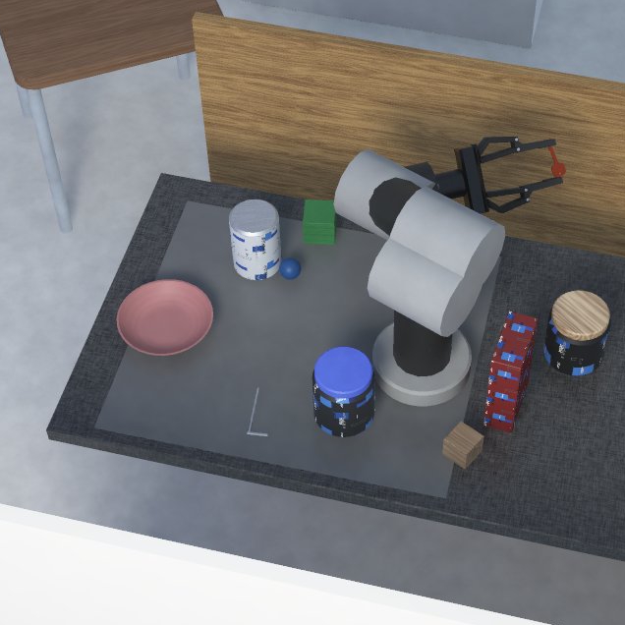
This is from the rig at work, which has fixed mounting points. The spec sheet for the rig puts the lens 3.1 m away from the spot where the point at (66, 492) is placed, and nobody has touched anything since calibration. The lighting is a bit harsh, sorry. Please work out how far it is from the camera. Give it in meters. 3.1
